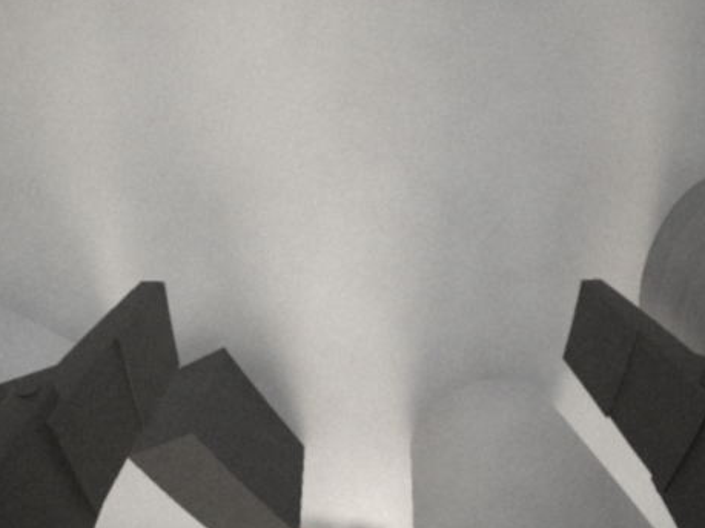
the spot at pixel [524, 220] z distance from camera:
12.6 centimetres
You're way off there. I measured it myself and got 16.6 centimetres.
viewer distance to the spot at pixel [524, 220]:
16.6 centimetres
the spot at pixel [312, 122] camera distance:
14.9 centimetres
